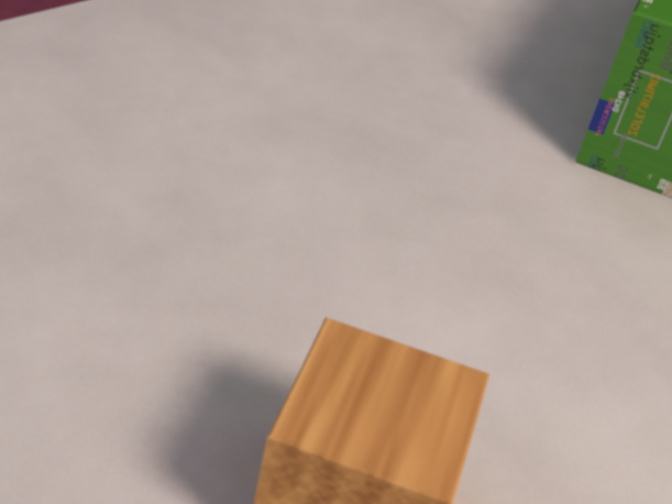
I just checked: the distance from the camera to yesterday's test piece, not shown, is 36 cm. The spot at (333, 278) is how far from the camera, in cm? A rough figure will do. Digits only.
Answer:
32
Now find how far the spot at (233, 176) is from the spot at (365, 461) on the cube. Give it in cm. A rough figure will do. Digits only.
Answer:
15
